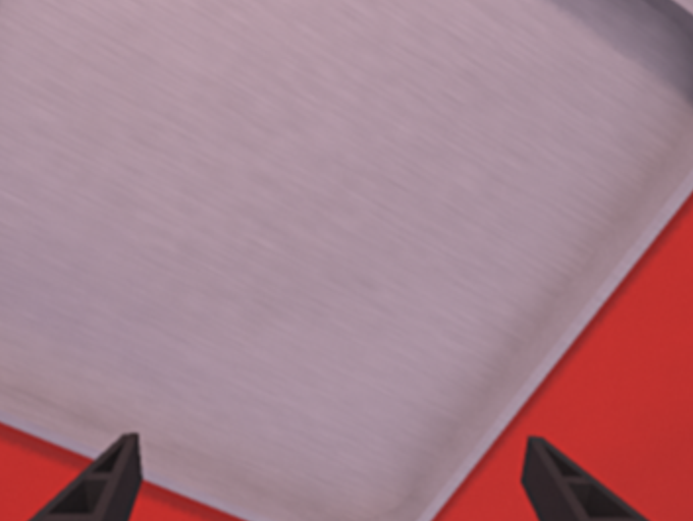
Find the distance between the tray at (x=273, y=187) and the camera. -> 28 cm
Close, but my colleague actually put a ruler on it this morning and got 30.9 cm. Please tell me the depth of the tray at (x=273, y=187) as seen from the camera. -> 30.9 cm
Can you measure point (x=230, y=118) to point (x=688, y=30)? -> 20.8 cm
